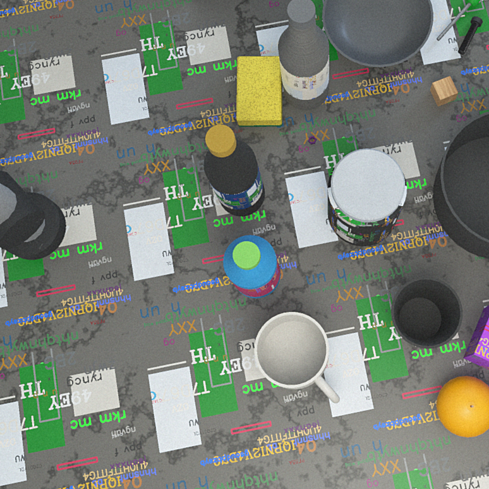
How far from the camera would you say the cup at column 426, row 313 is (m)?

Approx. 1.041 m

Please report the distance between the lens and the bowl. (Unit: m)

Approx. 1.14 m

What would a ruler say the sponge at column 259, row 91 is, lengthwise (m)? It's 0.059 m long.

0.059 m

